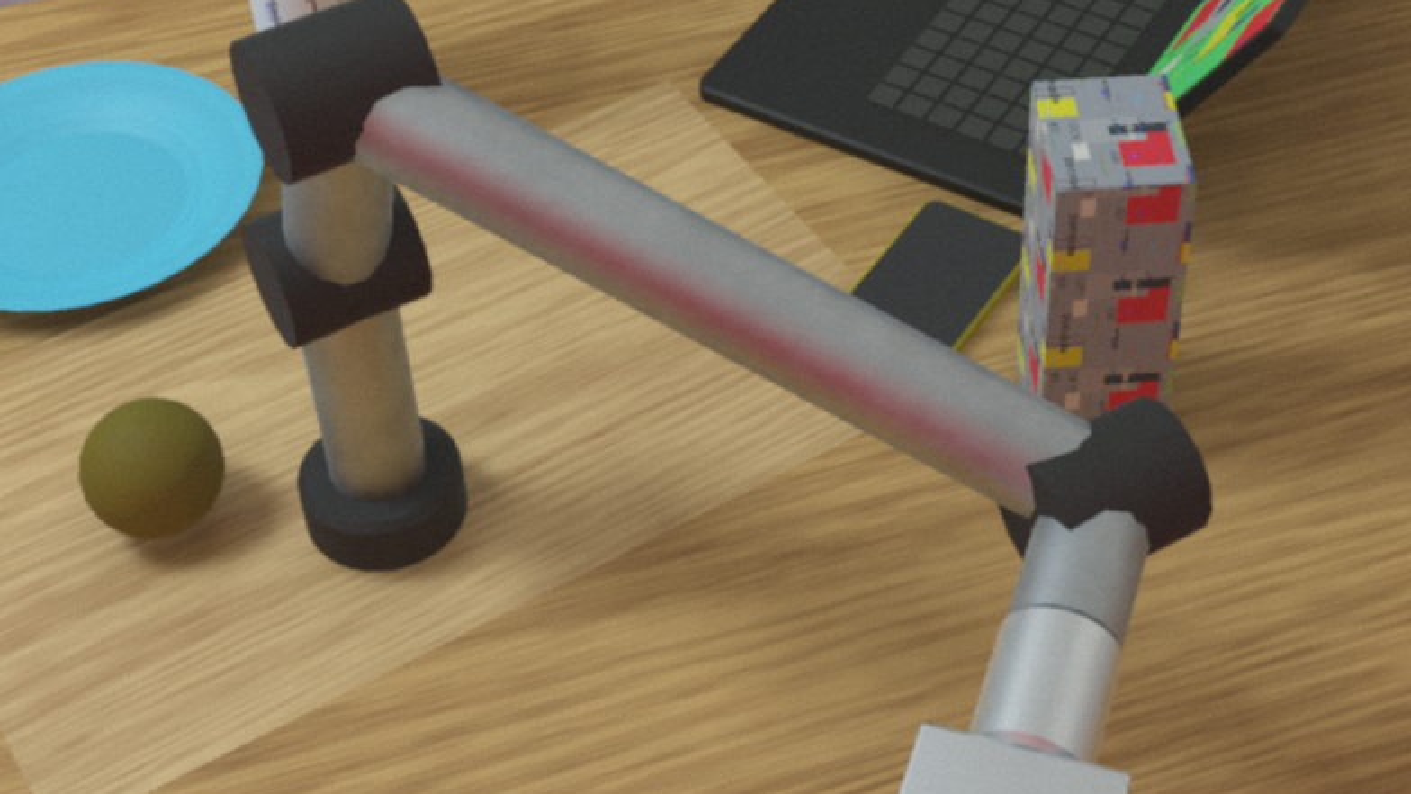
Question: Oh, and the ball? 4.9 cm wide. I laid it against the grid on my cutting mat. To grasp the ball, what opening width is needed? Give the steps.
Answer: True size ≈ 4.9 cm (as stated)
Answer: 4.9 cm
